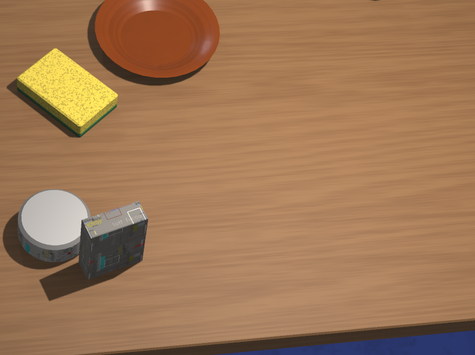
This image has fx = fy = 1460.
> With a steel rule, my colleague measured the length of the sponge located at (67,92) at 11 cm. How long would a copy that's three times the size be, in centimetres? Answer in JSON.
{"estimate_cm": 33}
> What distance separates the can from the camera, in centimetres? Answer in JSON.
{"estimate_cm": 164}
